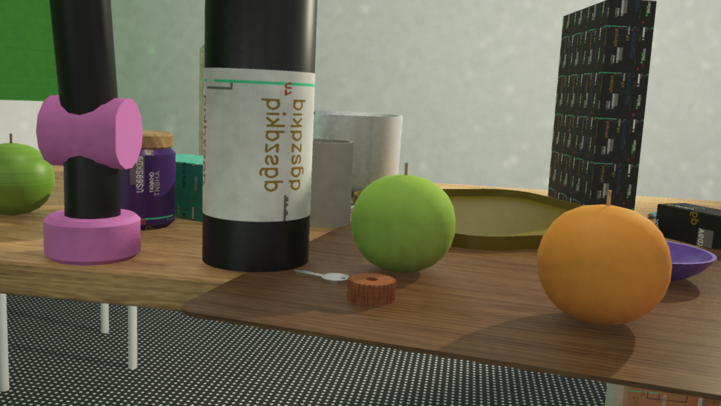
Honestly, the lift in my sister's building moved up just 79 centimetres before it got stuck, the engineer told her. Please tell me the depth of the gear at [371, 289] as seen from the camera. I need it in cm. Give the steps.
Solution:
Physical size ≈ 3.3 cm
Opposite edges: (347, 289), (395, 289)
Apparent size = 395 − 347 = 48 px
Focal length ≈ 700 px
Depth = focal length × physical size / apparent size = 700 × 3.3 / 48 = 48.1 cm
